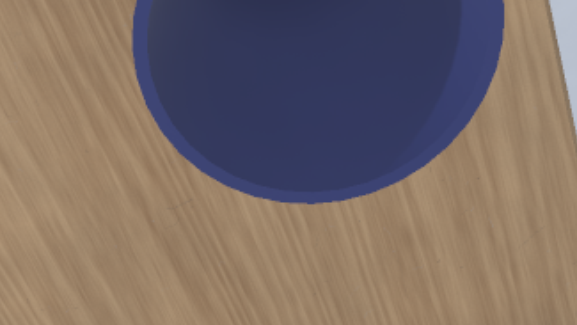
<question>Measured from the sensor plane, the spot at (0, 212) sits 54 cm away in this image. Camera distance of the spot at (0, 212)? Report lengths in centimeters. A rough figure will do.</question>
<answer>54 cm</answer>
